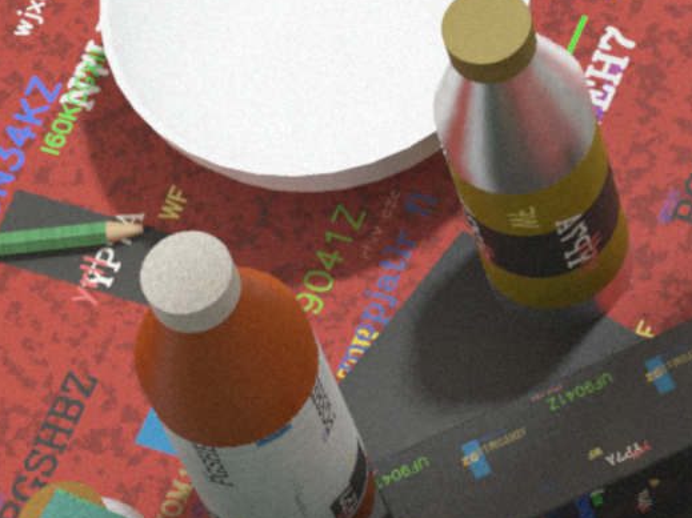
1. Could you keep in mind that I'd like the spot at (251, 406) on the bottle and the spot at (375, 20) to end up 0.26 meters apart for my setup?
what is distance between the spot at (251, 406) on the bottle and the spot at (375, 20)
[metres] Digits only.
0.25
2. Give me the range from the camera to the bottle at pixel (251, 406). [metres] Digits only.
1.38
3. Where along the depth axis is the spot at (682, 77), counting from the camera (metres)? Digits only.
1.55
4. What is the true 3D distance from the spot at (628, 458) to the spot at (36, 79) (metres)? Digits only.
0.3
